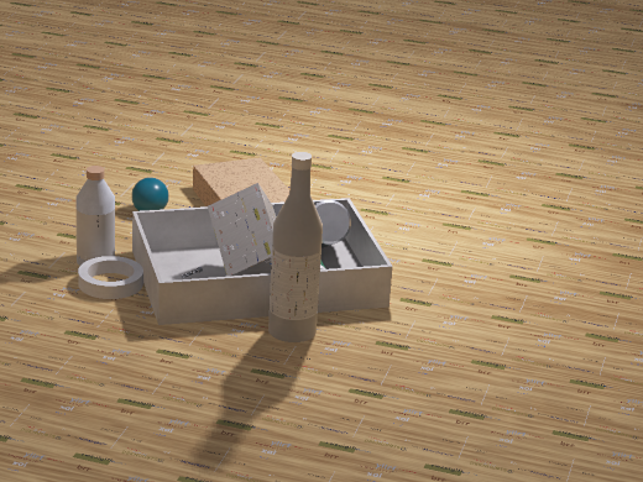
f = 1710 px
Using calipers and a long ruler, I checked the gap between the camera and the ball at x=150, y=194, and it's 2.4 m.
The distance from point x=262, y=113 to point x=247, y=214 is 0.6 m.
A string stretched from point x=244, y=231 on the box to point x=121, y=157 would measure 0.5 m.
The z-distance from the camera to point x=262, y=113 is 2.8 m.
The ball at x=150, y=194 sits 2.4 m from the camera.
